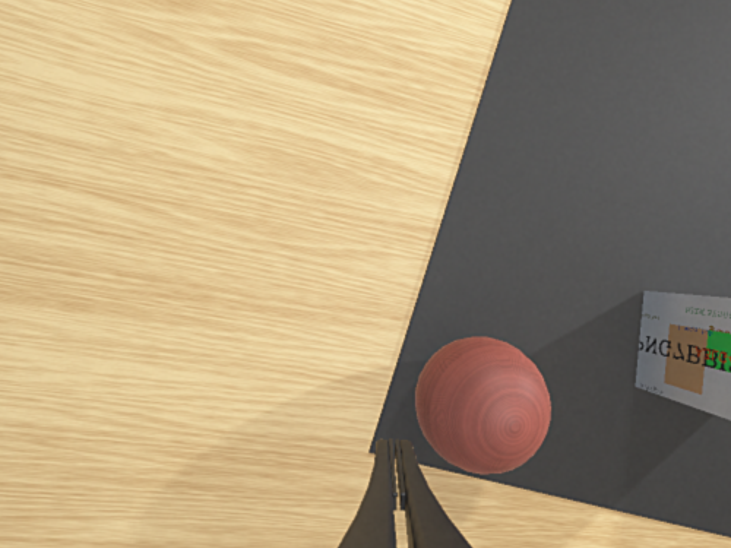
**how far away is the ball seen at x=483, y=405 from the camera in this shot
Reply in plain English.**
I'd estimate 16 centimetres.

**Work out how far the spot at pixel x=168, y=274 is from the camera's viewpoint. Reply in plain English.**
18.9 centimetres or so.

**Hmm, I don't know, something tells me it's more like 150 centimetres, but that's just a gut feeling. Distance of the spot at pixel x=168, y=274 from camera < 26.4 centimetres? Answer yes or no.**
Yes.

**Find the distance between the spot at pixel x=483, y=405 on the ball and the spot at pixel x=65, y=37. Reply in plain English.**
About 22.3 centimetres apart.

